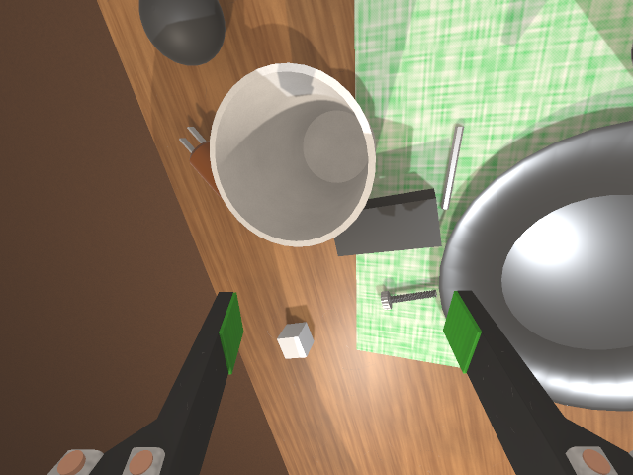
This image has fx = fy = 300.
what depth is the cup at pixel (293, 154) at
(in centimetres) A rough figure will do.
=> approximately 21 cm
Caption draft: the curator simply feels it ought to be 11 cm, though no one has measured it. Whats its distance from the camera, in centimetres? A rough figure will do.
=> approximately 21 cm
